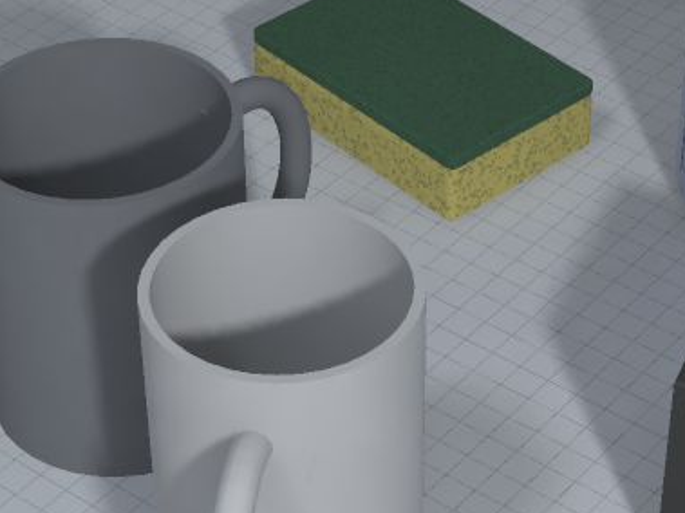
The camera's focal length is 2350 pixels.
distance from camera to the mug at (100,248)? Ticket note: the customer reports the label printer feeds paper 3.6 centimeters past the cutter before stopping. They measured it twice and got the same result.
64.2 centimeters

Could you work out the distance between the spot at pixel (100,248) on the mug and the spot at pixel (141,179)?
8.6 centimeters

